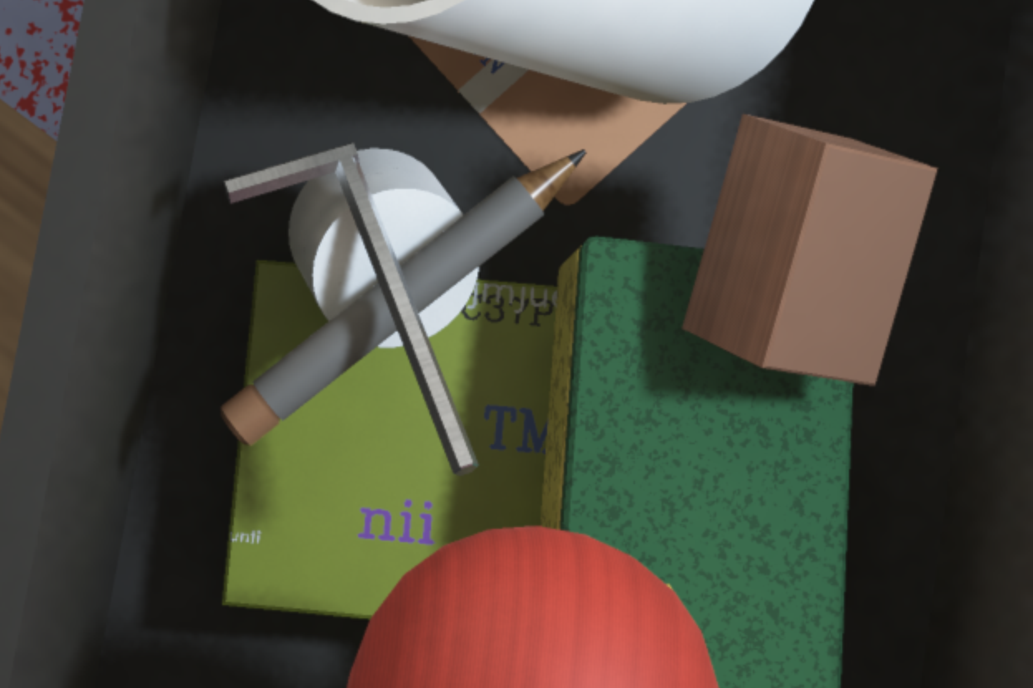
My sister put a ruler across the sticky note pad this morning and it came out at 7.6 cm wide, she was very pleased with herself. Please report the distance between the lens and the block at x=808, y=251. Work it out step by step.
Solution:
True span ~ 3.8 cm
Opposite edges: (712, 226), (903, 280)
Span in pixels = sqrt((903 - 712)**2 + (280 - 226)**2) = 198 px
Focal length ~ 2480 px
Distance = focal length * true span / span in pixels = 2480 * 3.8 / 198 = 47.6 cm
